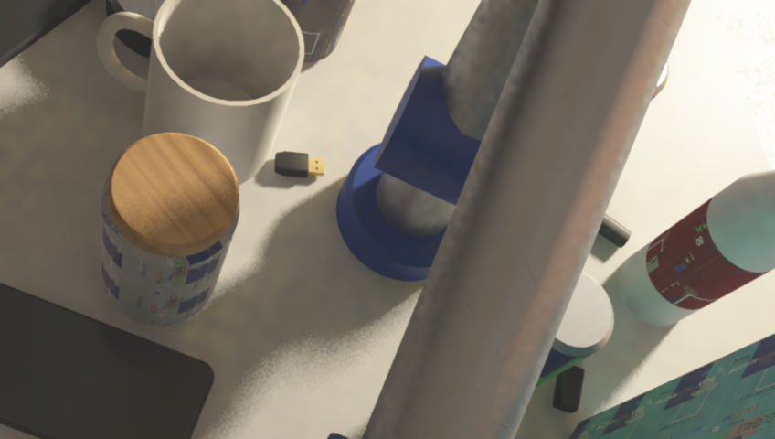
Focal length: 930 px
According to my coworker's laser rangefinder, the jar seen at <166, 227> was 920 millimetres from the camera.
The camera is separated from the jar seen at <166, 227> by 920 millimetres.
